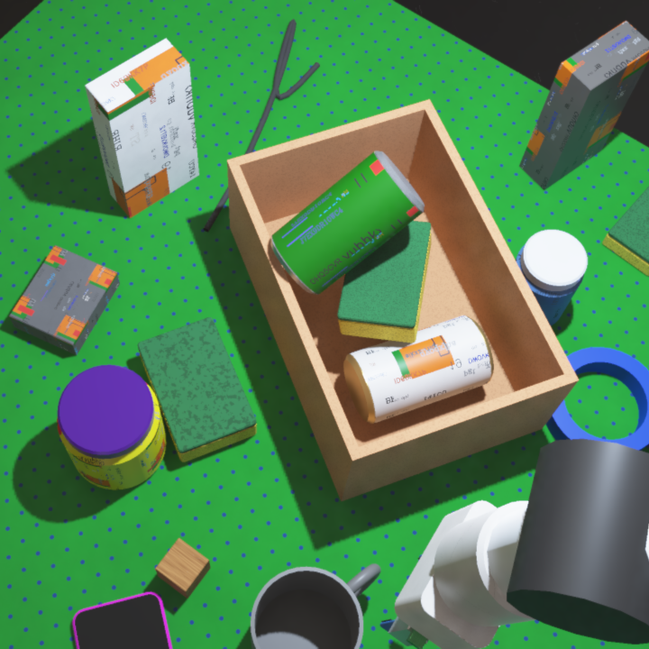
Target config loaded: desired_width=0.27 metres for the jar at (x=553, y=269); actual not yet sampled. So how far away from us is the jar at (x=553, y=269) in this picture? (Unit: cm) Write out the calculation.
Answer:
Physical size: about 5.8 cm
Endpoints: (529, 287), (586, 256)
Size in pixels = sqrt((586 - 529)^2 + (287 - 256)^2) = 65 px
Focal length: about 1030 px
Distance = focal length * physical size / size in pixels = 1030 * 5.8 / 65 = 91.9 cm
